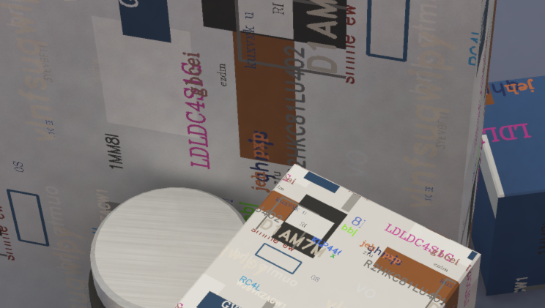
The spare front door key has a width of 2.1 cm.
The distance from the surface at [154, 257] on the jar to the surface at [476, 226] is 19.6 cm.
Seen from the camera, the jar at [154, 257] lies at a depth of 62.2 cm.
